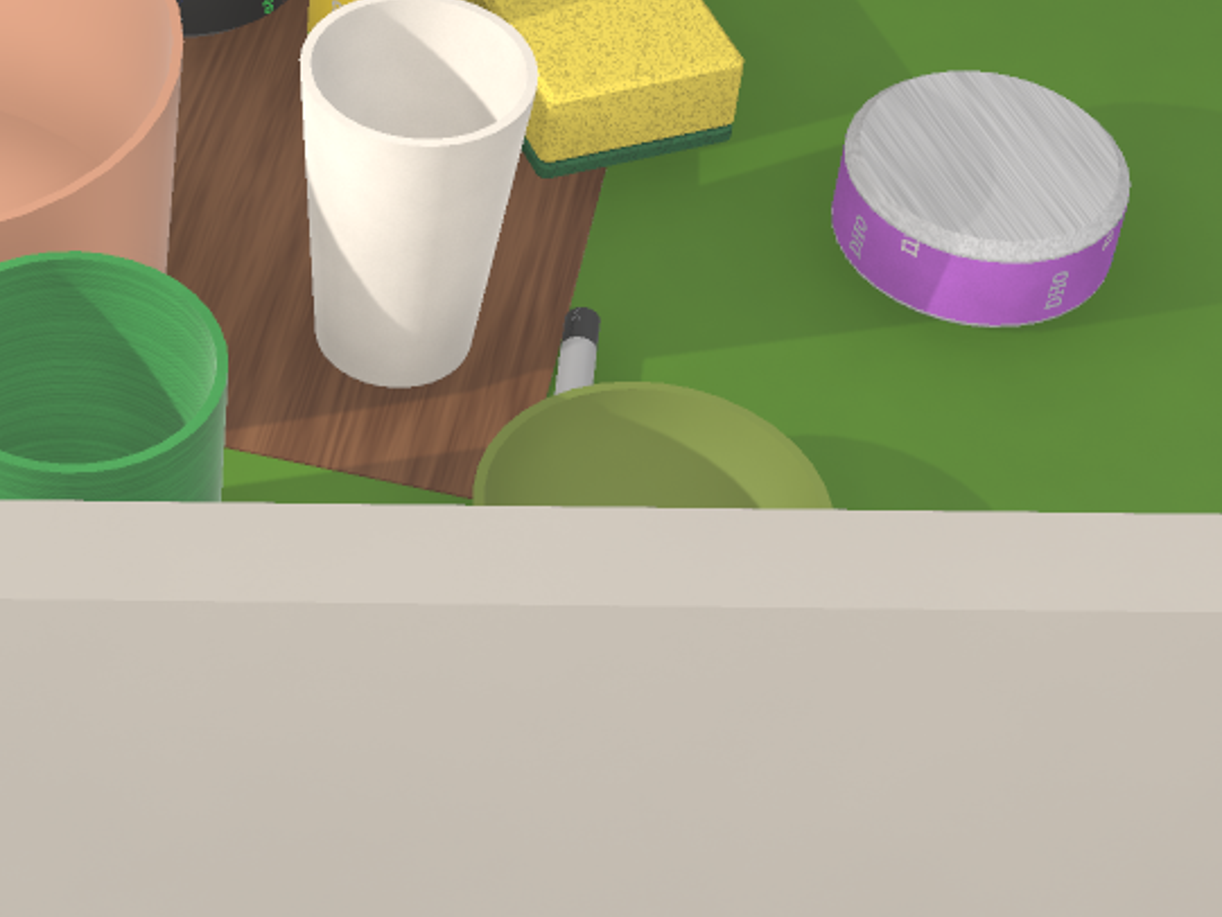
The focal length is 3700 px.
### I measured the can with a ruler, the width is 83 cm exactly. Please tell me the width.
Roughly 83 millimetres. The 83 cm figure must have the wrong number or unit.

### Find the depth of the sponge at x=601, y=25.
Approx. 1150 millimetres

